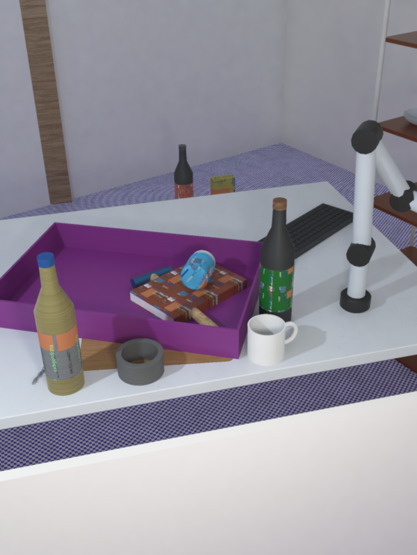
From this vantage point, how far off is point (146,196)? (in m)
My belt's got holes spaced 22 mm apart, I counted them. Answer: Approximately 3.96m
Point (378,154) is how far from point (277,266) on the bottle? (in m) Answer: Approximately 0.32m
